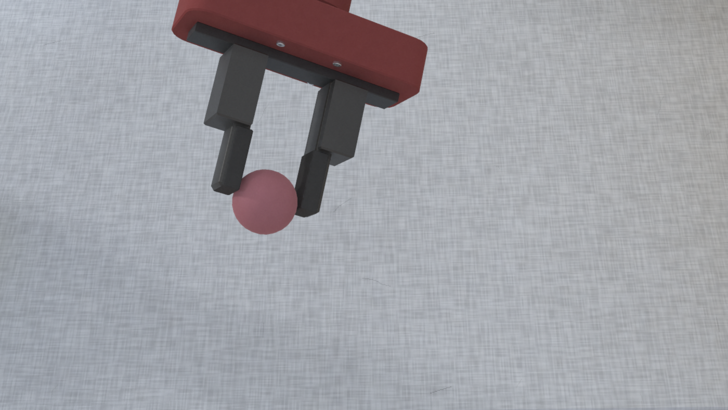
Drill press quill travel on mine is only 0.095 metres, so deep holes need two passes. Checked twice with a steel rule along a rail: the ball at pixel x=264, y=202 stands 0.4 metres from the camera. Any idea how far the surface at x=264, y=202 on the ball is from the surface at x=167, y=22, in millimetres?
290 millimeters

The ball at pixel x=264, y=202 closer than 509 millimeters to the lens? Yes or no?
yes

